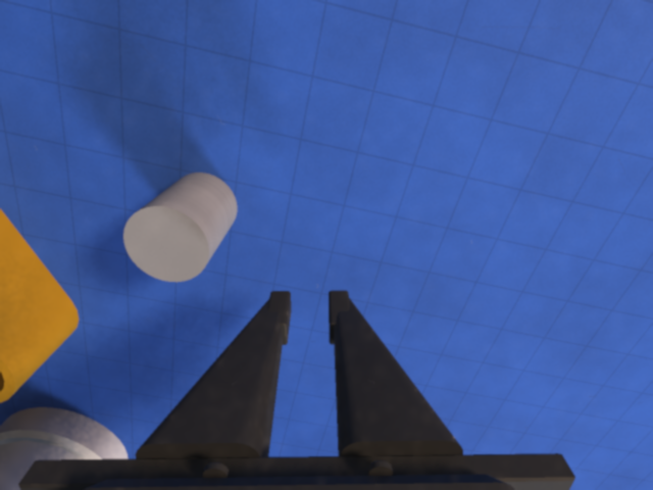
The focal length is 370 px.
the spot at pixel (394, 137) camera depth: 6 inches
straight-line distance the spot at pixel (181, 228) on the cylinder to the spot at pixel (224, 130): 2 inches
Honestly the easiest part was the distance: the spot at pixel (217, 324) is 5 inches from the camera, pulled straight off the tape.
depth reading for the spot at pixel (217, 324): 5 inches
